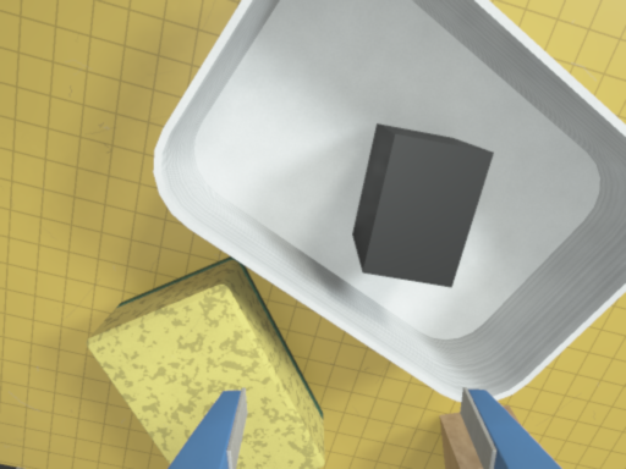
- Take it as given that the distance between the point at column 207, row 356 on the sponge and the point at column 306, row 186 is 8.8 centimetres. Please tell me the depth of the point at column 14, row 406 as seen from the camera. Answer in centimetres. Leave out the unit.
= 24.6
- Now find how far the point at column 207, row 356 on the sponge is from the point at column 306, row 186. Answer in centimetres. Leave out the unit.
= 8.8
